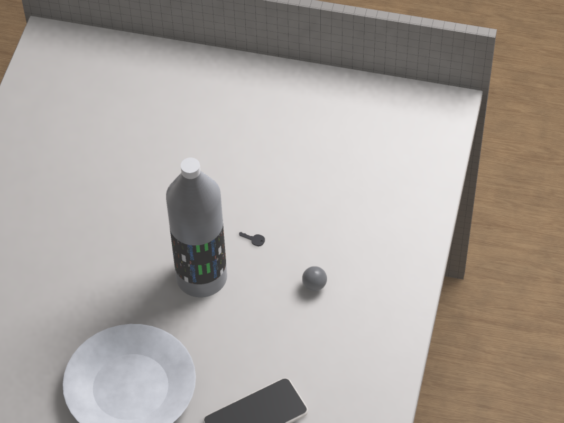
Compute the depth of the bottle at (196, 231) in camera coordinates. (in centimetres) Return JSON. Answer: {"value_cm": 262}
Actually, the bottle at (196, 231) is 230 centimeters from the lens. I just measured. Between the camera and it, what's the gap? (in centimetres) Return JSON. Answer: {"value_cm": 230}
